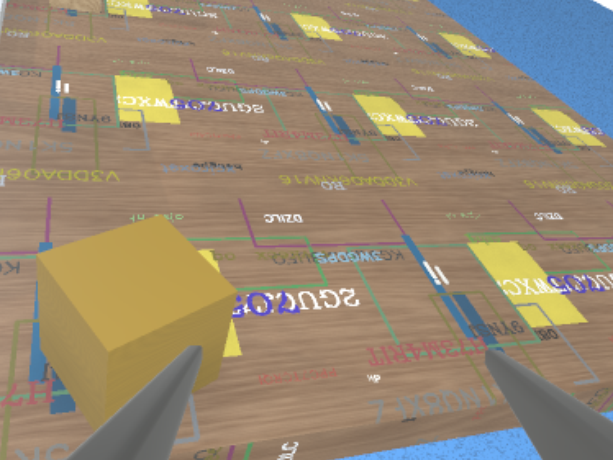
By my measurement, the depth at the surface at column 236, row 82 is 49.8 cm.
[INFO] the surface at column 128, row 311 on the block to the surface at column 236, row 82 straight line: 33.5 cm
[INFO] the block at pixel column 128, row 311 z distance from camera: 20.3 cm
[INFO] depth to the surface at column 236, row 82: 49.8 cm
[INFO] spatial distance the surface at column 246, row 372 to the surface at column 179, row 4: 49.2 cm
